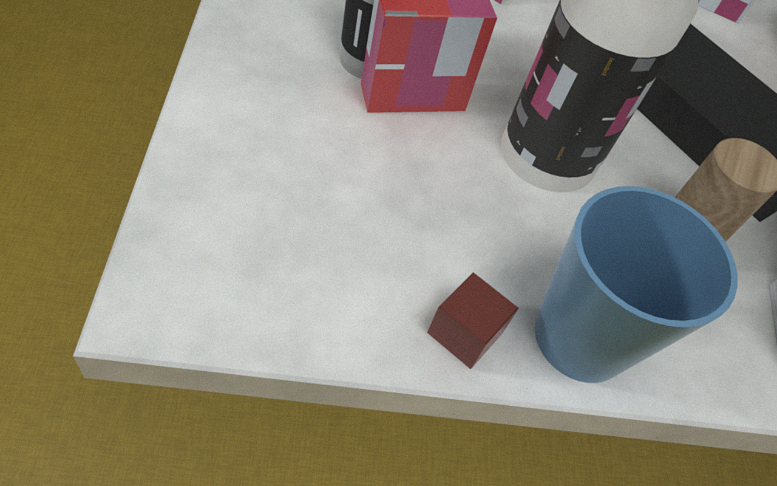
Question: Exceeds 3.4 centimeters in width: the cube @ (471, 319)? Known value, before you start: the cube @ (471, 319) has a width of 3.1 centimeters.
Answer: Nope.

